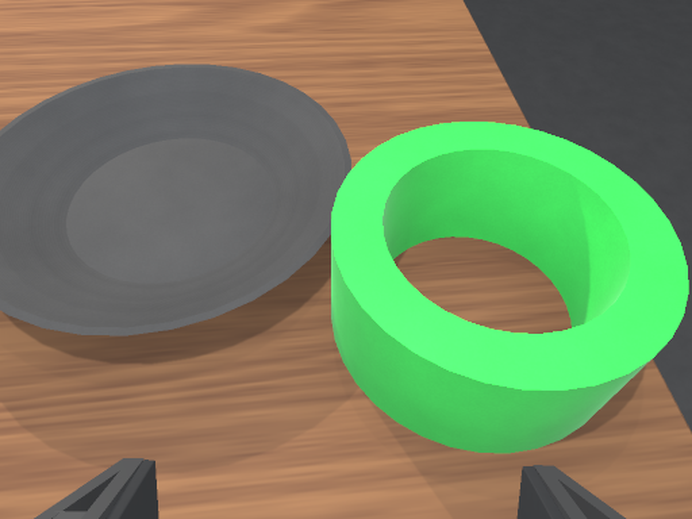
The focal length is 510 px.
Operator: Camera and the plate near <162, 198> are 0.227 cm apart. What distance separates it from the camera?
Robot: Roughly 0.227 m. The 0.227 cm figure must have the wrong number or unit.
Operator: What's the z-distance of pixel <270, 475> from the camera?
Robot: 0.159 m
